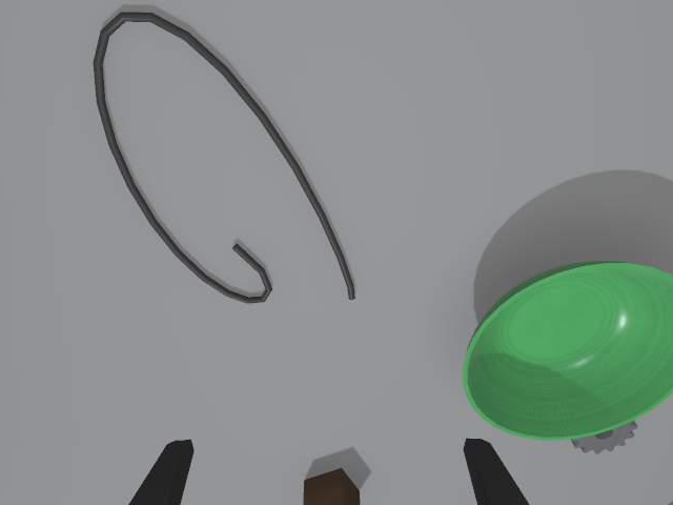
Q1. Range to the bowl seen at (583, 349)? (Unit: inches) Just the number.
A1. 13.2

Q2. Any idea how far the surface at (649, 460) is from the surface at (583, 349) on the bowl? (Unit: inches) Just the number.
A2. 6.2

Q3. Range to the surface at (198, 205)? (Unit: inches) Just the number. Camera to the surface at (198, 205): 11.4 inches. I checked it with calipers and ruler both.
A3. 11.4

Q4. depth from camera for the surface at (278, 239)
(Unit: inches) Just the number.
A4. 11.9

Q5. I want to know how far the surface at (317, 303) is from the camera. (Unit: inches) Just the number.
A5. 12.9

